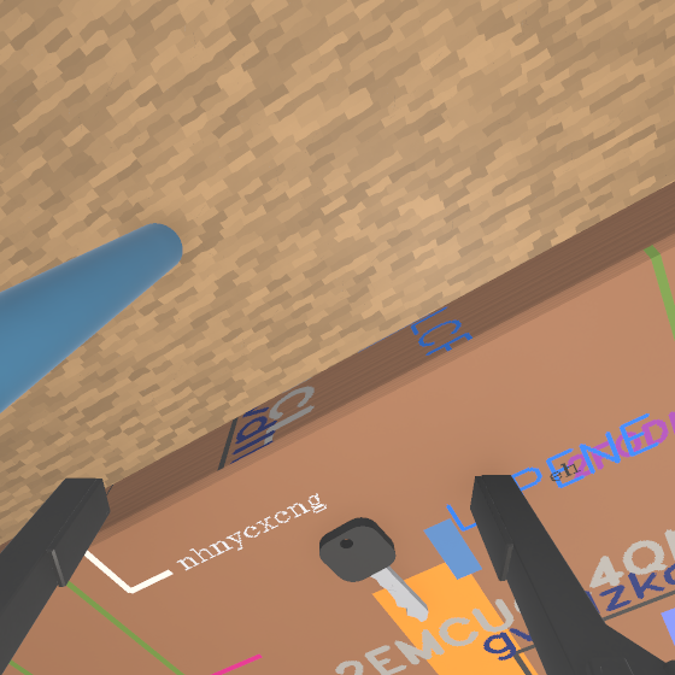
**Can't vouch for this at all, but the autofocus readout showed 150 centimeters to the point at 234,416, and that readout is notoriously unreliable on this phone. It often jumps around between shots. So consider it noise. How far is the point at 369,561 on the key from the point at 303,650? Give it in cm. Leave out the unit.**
5.2

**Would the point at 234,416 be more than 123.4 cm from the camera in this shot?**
no

